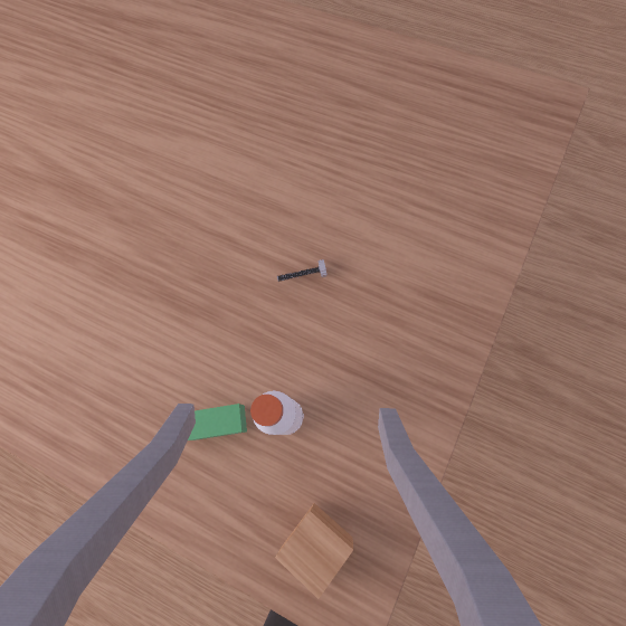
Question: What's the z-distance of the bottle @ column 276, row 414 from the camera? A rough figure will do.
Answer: About 40 cm.

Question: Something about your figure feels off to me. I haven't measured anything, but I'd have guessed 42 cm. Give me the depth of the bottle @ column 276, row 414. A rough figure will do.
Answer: Maybe 40 cm.

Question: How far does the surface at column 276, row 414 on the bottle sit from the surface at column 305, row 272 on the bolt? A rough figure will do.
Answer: Looks like 23 cm.

